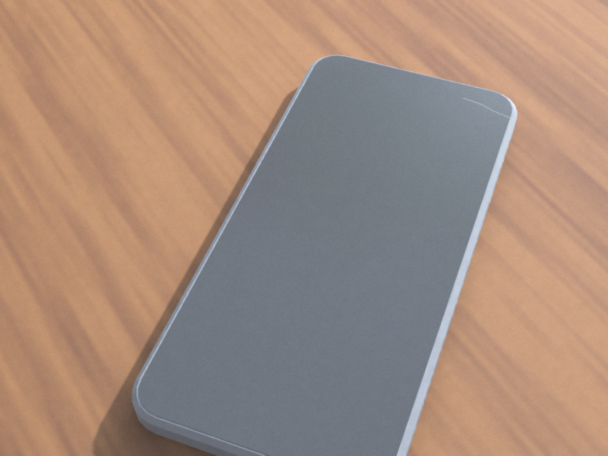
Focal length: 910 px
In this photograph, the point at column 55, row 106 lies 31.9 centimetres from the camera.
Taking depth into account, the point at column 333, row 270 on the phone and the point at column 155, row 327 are 5.3 centimetres apart.
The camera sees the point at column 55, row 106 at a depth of 31.9 centimetres.
